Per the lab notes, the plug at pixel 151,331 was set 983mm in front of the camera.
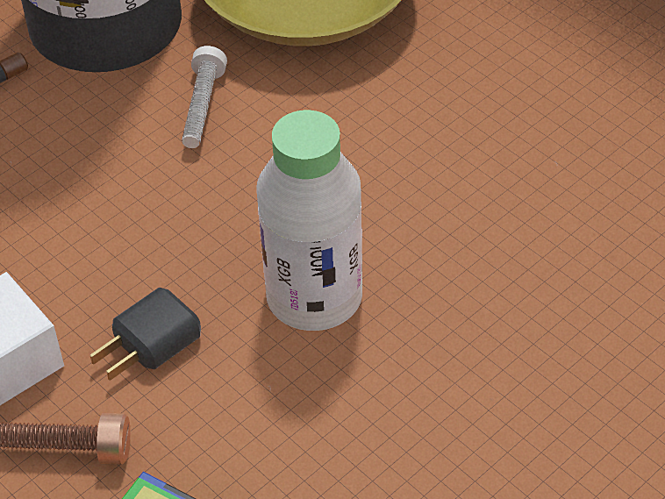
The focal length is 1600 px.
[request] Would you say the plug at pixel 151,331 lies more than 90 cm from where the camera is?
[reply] yes
